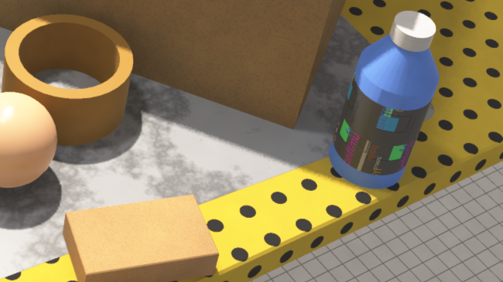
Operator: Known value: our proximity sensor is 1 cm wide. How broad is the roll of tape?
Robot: Roughly 9.4 cm
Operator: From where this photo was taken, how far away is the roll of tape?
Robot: Roughly 96.6 cm
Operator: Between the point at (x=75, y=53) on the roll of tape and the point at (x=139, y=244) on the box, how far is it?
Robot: Roughly 20.1 cm
